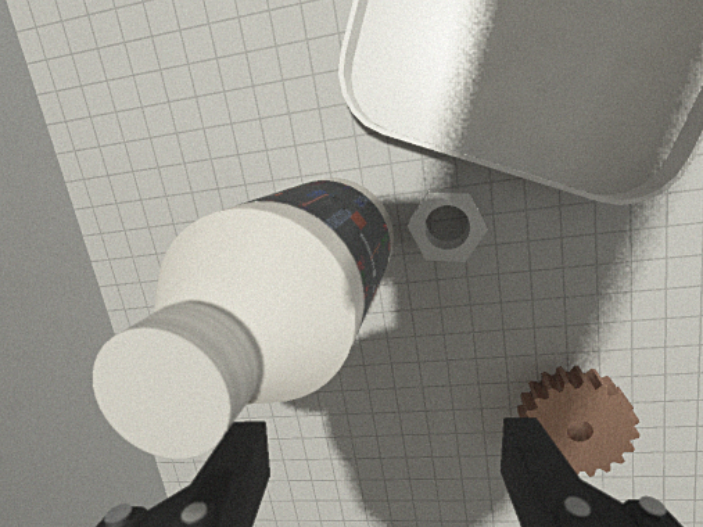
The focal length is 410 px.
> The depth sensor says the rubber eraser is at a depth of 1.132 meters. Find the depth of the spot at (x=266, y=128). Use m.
0.208 meters
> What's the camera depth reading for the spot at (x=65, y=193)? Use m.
1.224 meters
